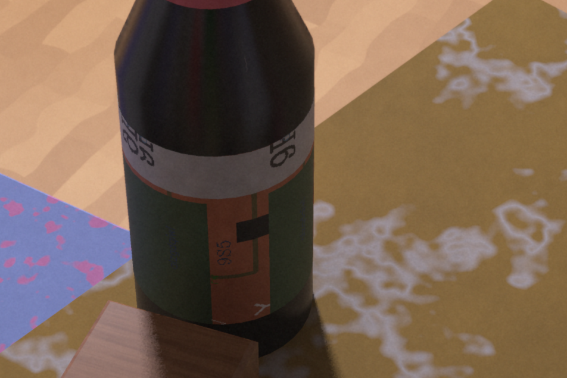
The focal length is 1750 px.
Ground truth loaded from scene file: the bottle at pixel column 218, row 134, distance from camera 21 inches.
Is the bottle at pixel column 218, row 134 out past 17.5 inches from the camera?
yes

